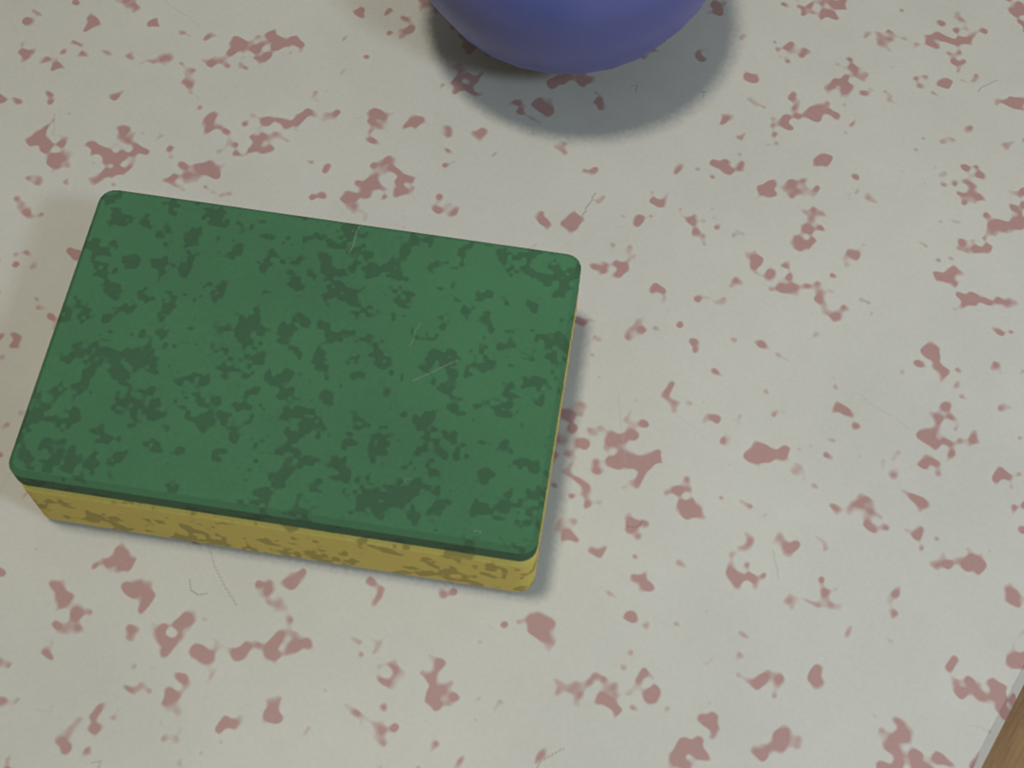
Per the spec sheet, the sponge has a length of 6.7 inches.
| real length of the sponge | 6.7 inches |
